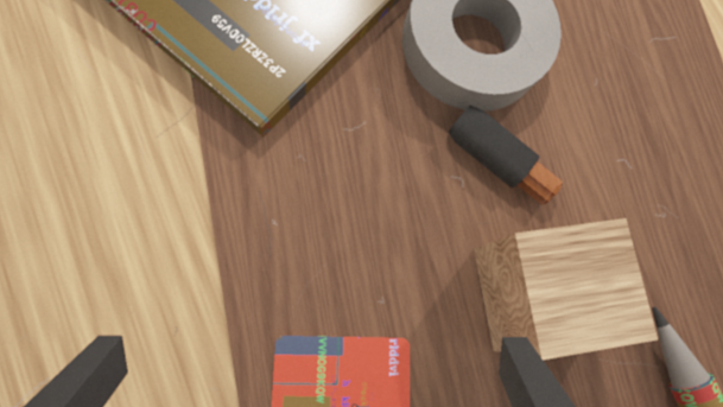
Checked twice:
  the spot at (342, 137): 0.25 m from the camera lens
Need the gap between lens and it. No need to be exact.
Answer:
0.25 m
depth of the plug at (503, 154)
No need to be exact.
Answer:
0.24 m
